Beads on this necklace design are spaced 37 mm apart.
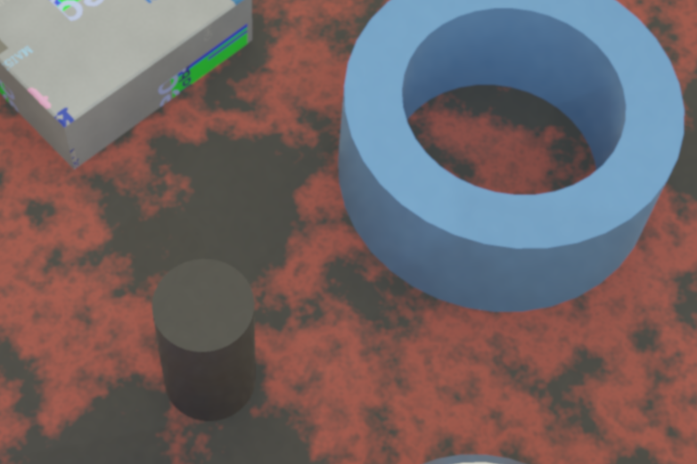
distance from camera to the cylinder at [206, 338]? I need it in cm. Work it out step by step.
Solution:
Physical size ≈ 3.0 cm
Edges: (157, 341), (254, 339)
Apparent size = √((254 - 157)² + (341 - 339)²) = 97 px
Focal length ≈ 1400 px
Distance = focal length × physical size / apparent size = 1400 × 3.0 / 97 = 43.3 cm
